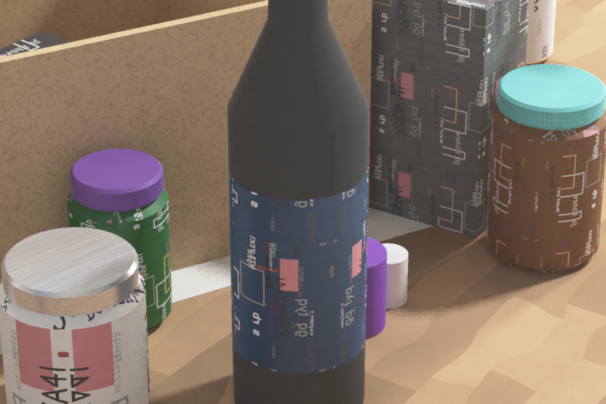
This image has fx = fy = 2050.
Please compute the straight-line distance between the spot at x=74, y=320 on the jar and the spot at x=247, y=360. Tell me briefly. Roughly 104 millimeters in a straight line.
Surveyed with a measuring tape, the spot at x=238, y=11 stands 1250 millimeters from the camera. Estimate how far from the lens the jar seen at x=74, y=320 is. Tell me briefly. It's 1109 millimeters away.
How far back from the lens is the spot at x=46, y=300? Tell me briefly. The depth is 1103 millimeters.
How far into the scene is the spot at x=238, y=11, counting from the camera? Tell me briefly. The camera is 1250 millimeters from the spot at x=238, y=11.
